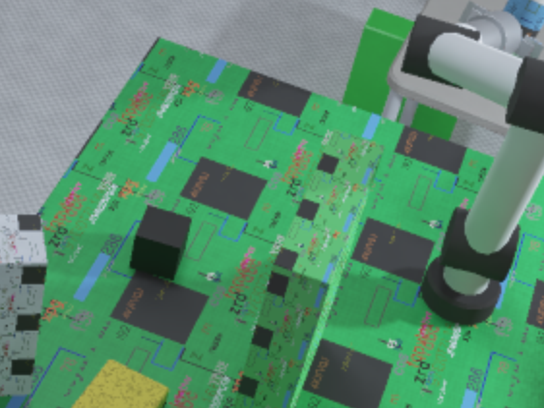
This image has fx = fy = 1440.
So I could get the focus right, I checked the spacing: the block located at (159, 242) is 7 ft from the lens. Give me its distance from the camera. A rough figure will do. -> 7 ft
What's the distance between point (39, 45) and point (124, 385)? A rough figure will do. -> 8 ft
